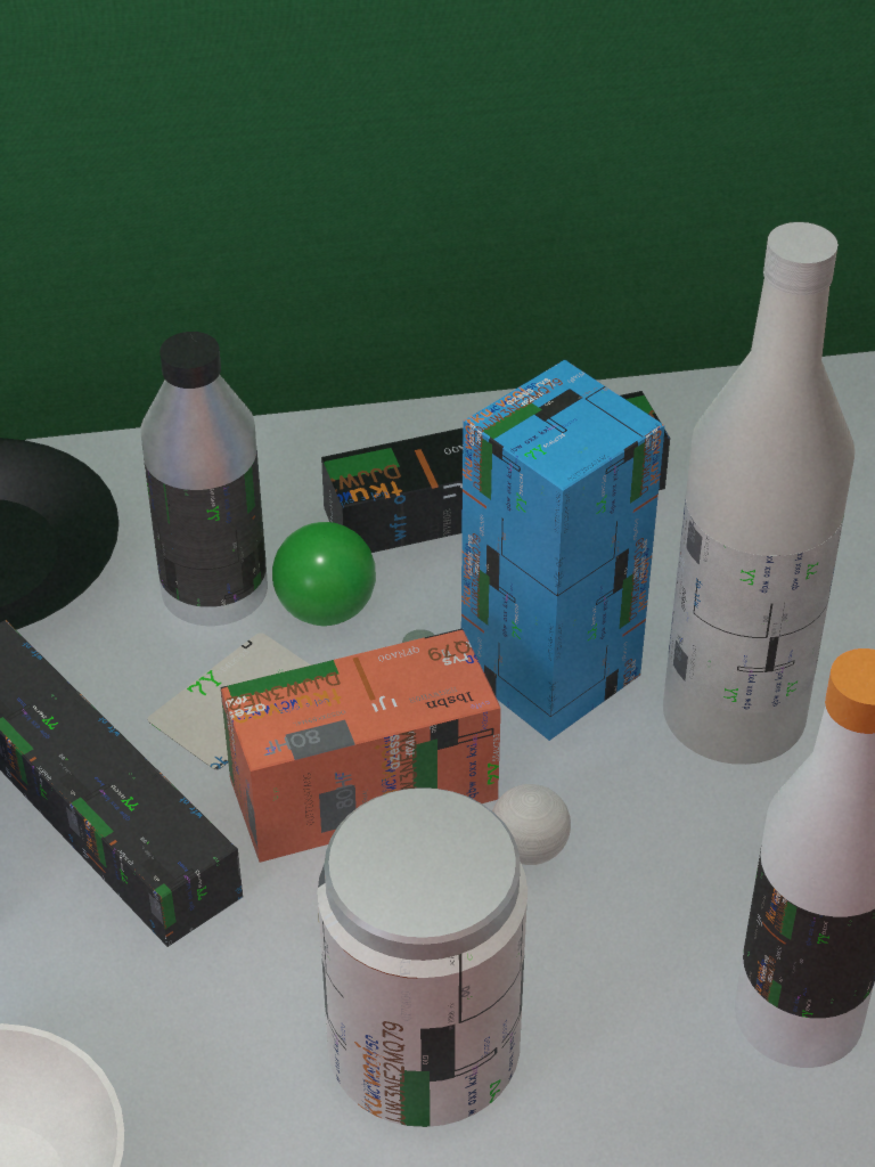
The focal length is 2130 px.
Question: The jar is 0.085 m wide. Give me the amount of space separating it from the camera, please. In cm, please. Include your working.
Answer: Physical size = 8.5 cm (your figure)
Edge pixels: (321, 957), (523, 957)
Size in pixels = 523 - 321 = 202 px
Depth = focal length * physical size / size in pixels = 2130 * 8.5 / 202 = 89.6 cm
